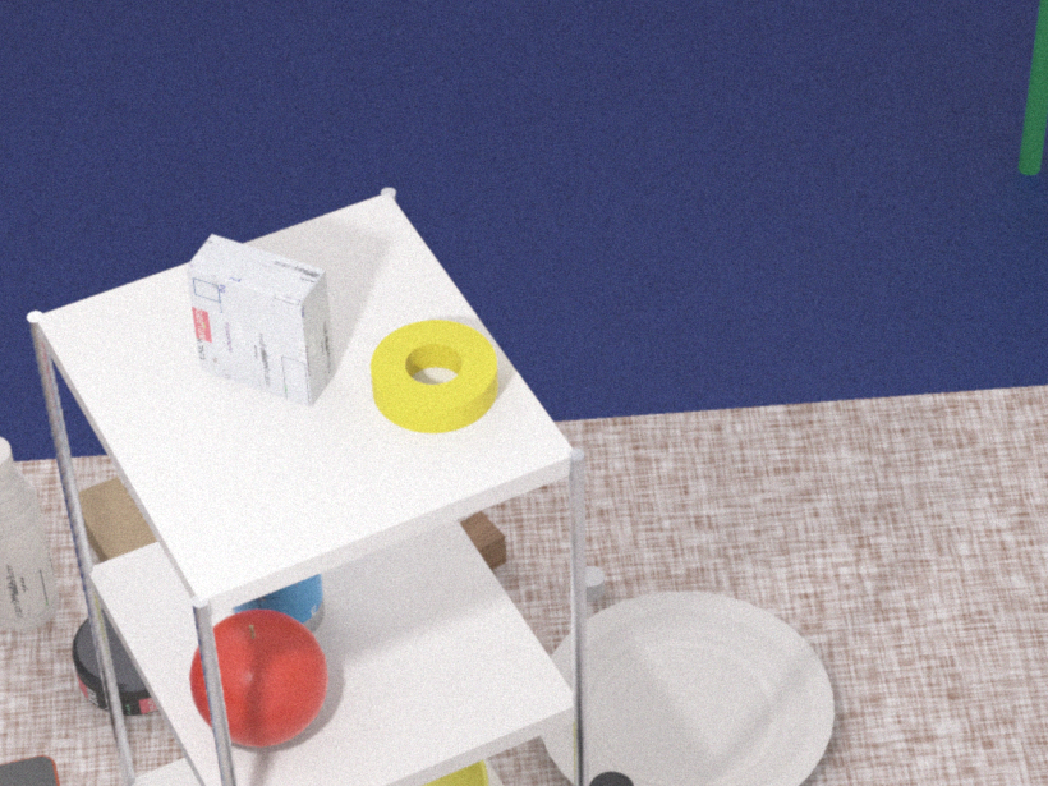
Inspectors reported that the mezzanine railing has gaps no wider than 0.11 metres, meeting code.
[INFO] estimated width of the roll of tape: 0.07 metres
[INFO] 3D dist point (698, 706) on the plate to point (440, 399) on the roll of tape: 0.52 metres
